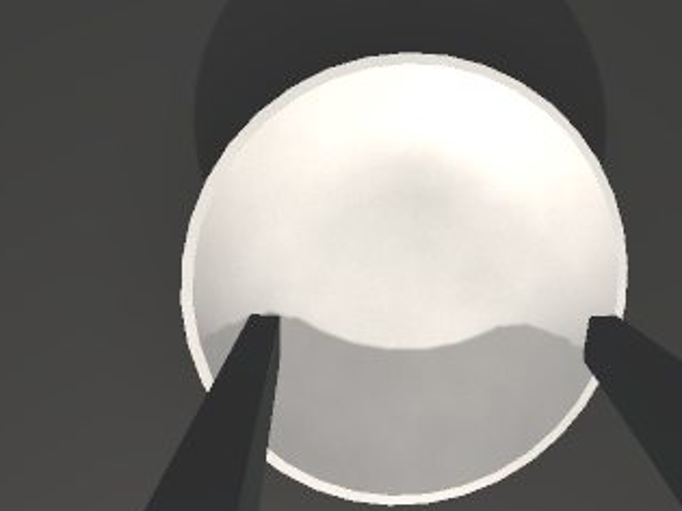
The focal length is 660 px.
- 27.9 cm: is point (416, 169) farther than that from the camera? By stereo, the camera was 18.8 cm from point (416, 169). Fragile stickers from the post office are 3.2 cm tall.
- no
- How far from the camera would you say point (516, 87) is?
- It's 16.8 cm away.
